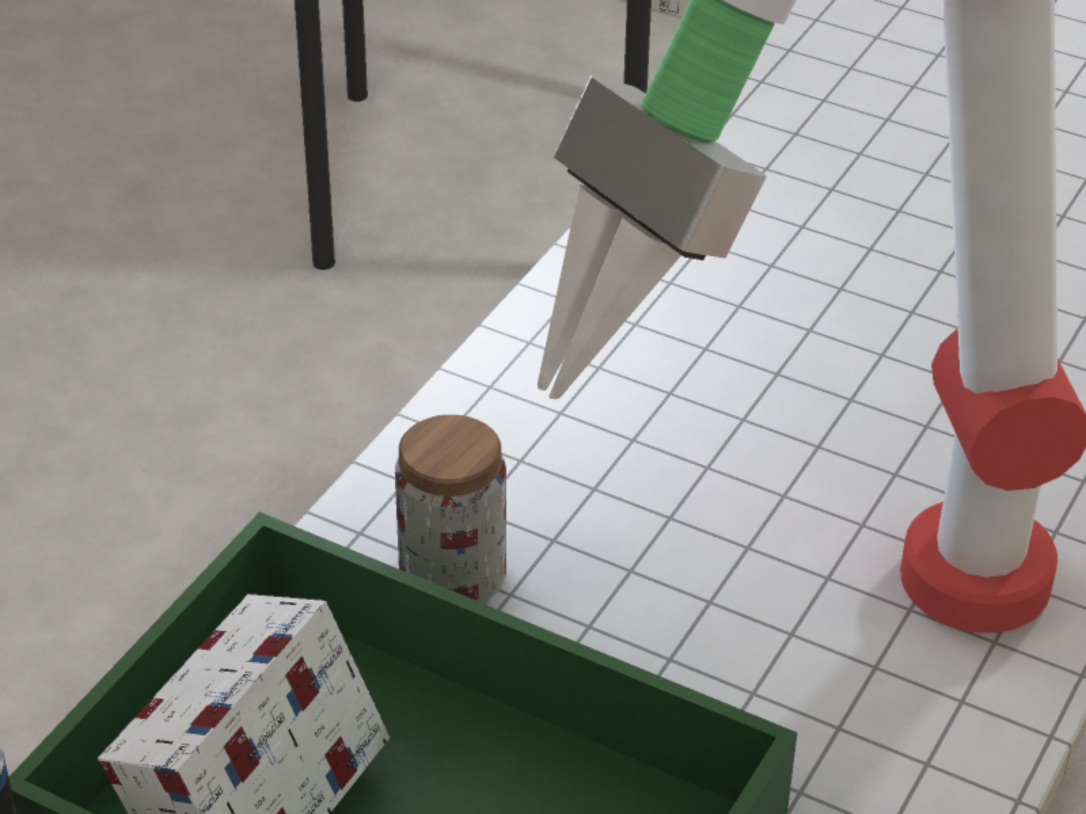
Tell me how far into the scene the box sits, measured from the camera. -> 4.2 feet from the camera.
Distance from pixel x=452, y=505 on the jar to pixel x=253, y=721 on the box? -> Around 0.7 feet.
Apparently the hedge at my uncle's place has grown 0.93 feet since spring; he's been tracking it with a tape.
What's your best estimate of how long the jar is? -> Looks like 0.4 feet.
